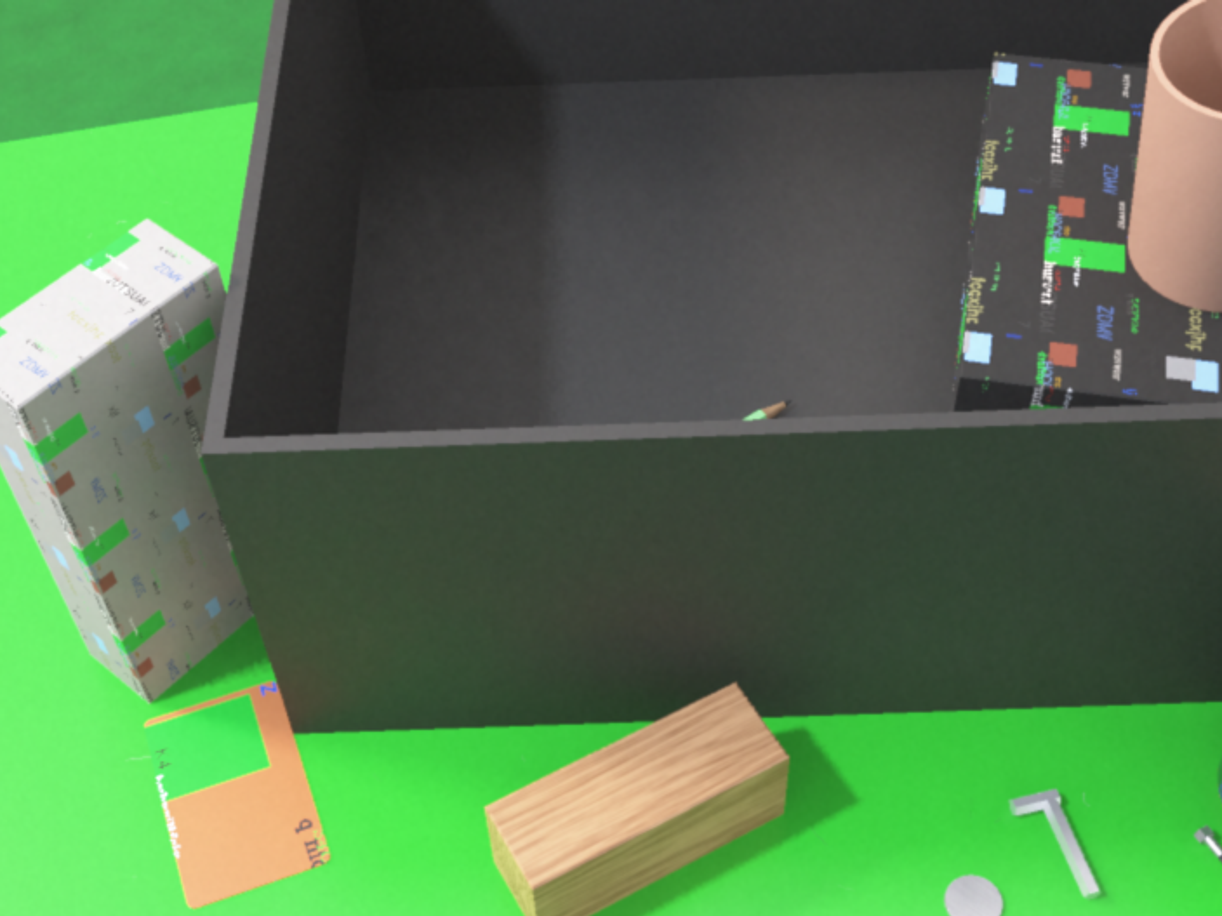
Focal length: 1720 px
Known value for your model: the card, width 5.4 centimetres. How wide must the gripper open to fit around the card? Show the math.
True size = 5.4 cm (given)
There's nothing to calculate: the width is 5.4 cm.
